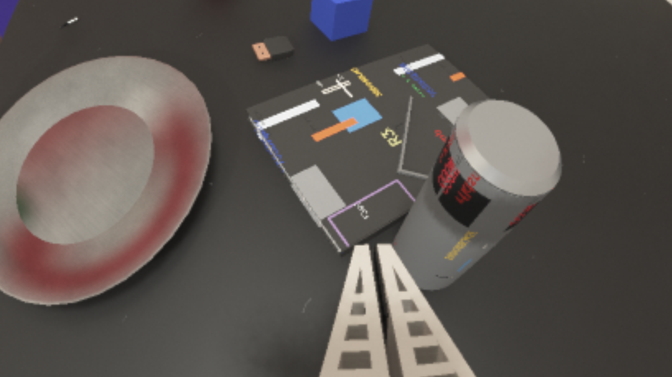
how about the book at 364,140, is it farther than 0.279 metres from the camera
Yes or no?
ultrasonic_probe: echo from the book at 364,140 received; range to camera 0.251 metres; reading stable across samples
No.
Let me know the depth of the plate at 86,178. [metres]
~0.221 metres.
